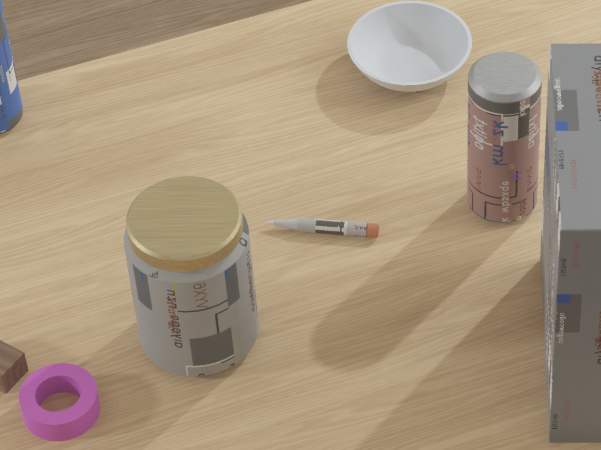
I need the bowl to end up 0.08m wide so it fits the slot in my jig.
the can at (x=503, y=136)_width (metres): 0.05
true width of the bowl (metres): 0.1
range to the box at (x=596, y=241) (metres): 1.32
